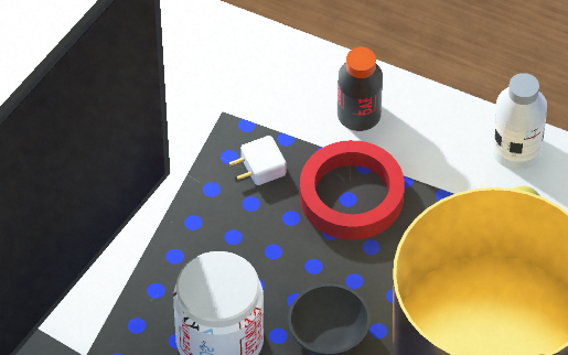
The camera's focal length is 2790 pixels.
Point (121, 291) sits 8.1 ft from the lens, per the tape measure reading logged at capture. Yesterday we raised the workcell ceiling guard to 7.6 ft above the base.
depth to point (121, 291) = 8.1 ft.
